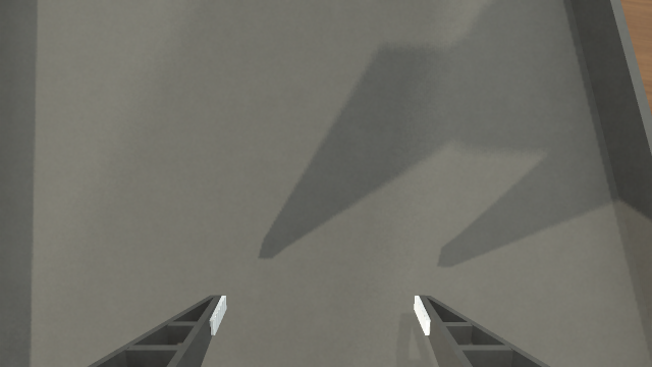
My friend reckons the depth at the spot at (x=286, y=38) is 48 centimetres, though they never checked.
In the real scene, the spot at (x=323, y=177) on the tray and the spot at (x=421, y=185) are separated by 4 centimetres, point to point.
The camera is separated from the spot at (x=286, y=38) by 16 centimetres.
